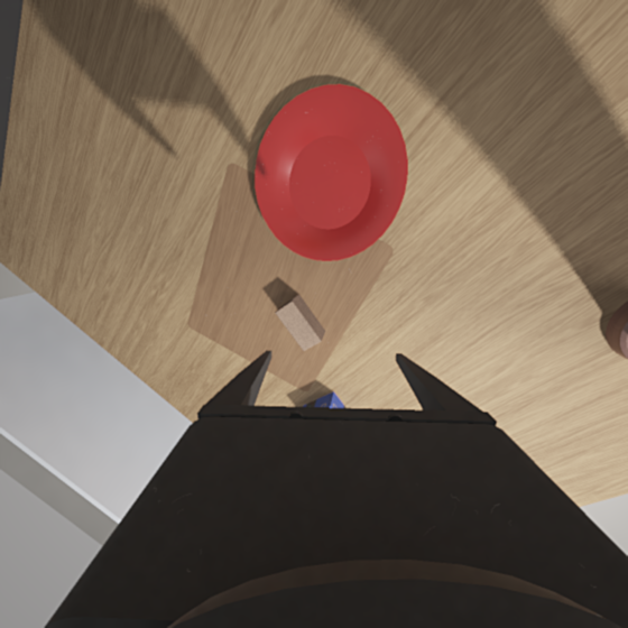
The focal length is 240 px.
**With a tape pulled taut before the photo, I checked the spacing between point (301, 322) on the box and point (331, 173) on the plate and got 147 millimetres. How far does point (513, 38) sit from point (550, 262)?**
approximately 170 millimetres

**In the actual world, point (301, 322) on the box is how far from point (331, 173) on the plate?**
147 millimetres

